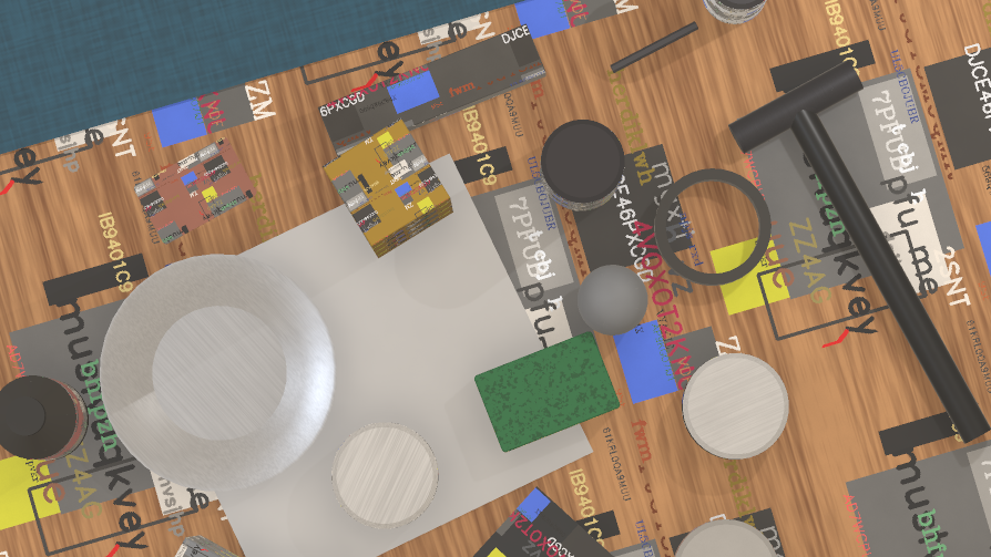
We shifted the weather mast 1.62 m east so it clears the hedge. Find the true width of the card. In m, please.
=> 0.05 m
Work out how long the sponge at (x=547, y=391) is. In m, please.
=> 0.1 m
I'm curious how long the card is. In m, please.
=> 0.08 m
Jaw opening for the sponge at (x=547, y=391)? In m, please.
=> 0.07 m
